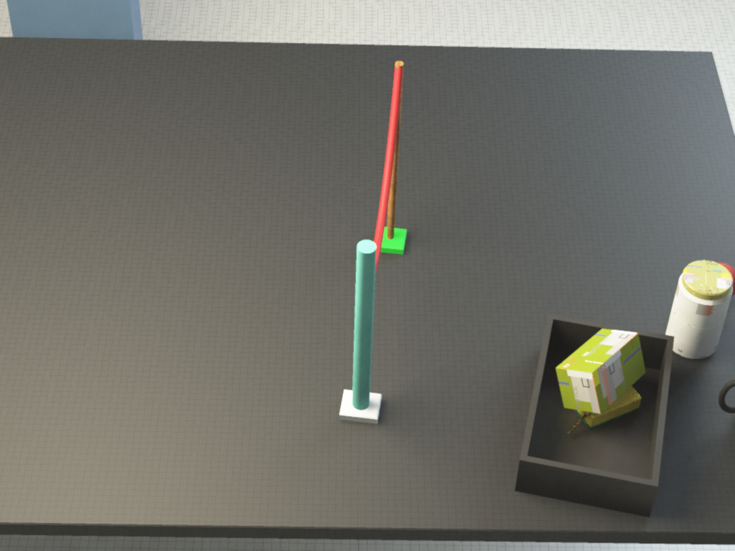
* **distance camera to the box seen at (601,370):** 2.24 m
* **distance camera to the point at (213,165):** 2.73 m
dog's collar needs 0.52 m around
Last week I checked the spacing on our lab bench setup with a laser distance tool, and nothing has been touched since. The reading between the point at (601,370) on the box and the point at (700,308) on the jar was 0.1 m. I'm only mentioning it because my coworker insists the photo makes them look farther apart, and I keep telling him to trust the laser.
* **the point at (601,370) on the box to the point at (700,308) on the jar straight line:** 0.1 m
